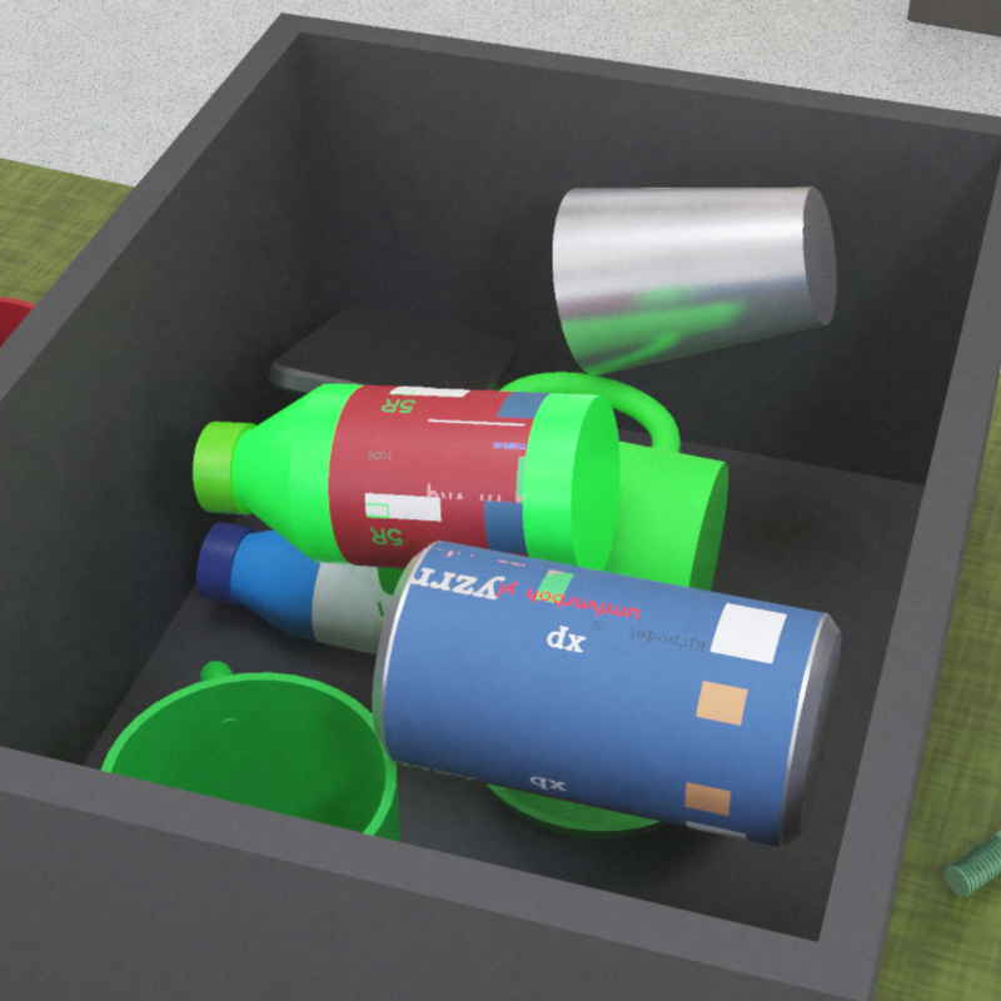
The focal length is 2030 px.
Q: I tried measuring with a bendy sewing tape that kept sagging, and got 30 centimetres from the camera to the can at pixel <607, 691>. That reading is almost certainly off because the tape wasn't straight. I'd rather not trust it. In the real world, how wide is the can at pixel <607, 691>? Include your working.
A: Distance from the camera: about 56.5 cm
Edge pixels: (580, 803), (626, 576)
Apparent span = sqrt((626 - 580)^2 + (803 - 576)^2) = 232 px
Physical span = distance from the camera * apparent span / focal length = 56.5 * 232 / 2030 = 6.5 cm
